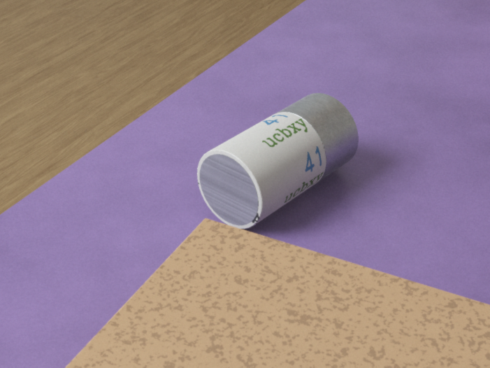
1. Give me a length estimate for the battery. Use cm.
5.5 centimetres.
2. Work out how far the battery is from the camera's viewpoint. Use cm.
26.6 centimetres.
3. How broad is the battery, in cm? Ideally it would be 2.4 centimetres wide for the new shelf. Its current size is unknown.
2.5 centimetres.
